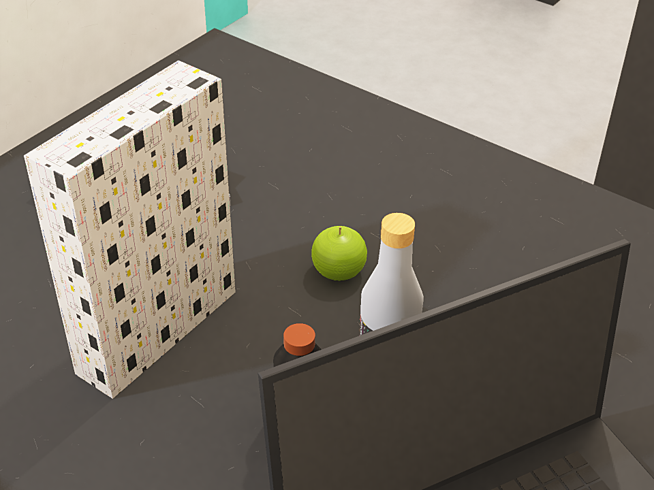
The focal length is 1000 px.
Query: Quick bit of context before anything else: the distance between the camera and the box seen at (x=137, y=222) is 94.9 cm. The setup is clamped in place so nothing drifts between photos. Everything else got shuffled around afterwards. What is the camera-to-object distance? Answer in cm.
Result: 94.9 cm.
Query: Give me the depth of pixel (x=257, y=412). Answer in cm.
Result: 102.8 cm.
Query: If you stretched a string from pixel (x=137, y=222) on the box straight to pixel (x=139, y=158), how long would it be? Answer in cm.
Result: 7 cm.
